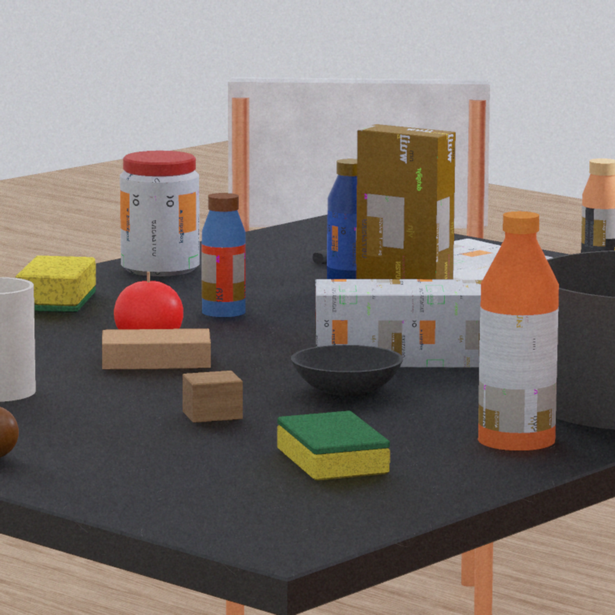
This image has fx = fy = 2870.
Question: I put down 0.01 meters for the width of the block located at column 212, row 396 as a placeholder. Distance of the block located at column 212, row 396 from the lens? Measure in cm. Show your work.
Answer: Physical span ~ 5.0 cm
Endpoints: (182, 398), (242, 394)
Span in pixels = sqrt((242 - 182)**2 + (398 - 394)**2) = 60 px
Depth = focal length * physical span / span in pixels = 2870 * 5.0 / 60 = 239.2 cm
